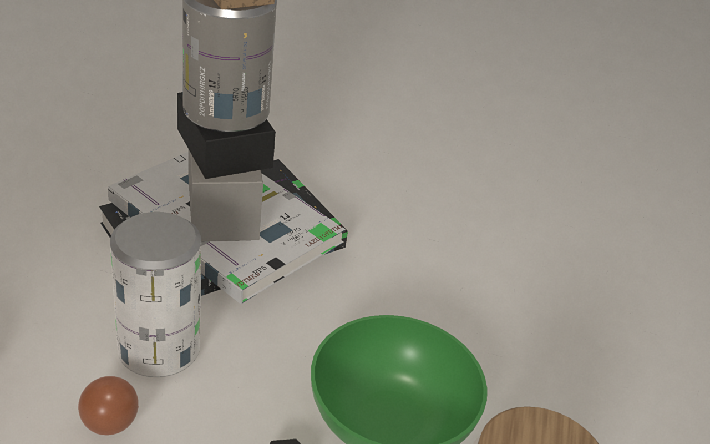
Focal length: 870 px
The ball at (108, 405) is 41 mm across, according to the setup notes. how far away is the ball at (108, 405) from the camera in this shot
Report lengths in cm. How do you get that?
True size ≈ 4.1 cm (from the question)
Edges: (86, 387), (130, 424)
Apparent size = √((130 - 86)² + (424 - 387)²) = 57 px
Distance = focal length × true size / apparent size = 870 × 4.1 / 57 = 62.6 cm
